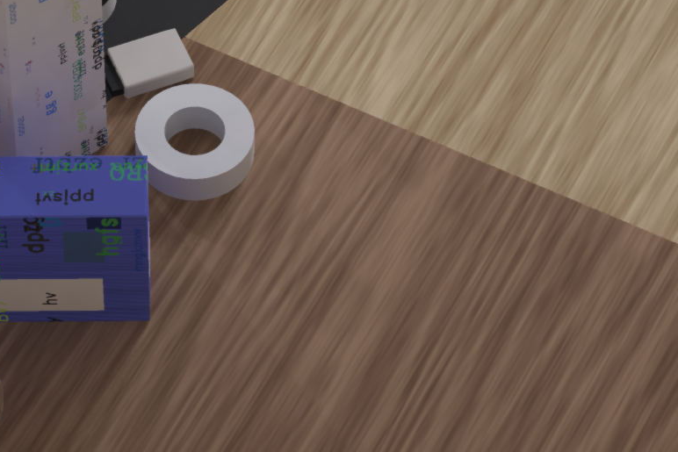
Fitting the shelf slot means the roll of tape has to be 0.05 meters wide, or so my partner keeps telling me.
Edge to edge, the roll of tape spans 0.06 meters.
